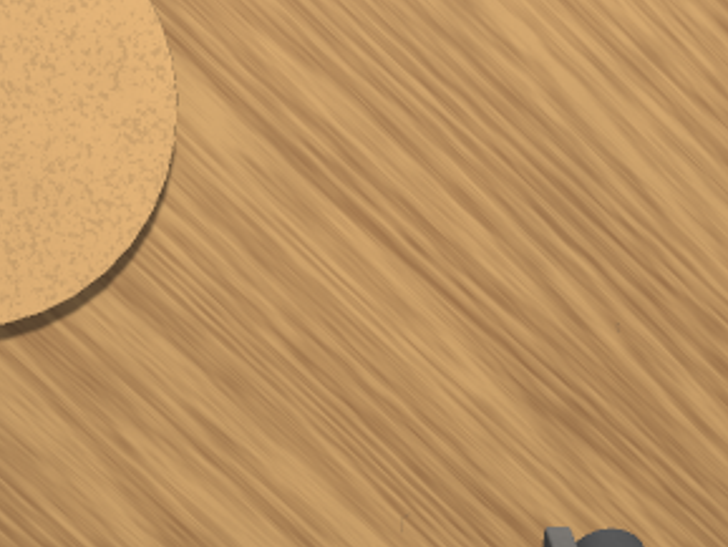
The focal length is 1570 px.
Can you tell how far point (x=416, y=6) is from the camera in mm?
348 millimeters
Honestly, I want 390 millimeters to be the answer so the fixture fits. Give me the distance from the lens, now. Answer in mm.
348 millimeters
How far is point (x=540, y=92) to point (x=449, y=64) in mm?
21 millimeters
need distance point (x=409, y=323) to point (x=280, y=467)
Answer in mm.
46 millimeters
